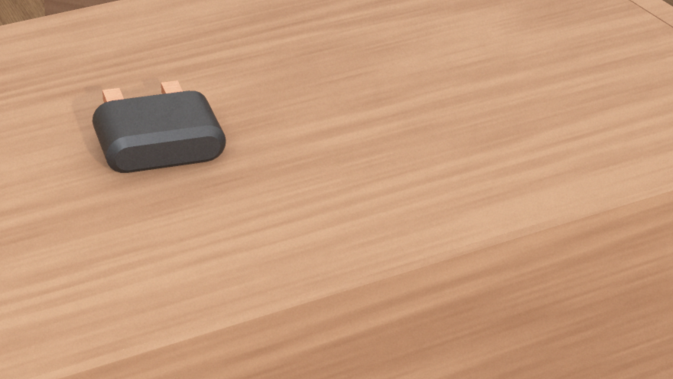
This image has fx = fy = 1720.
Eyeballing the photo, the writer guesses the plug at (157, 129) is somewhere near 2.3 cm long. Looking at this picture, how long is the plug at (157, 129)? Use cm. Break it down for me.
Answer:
Distance from the camera ≈ 60.2 cm
Endpoints: (96, 134), (216, 117)
Span in pixels = √((216 − 96)² + (134 − 117)²) = 121 px
True span = distance from the camera × span in pixels / focal length = 60.2 × 121 / 1720 = 4.2 cm
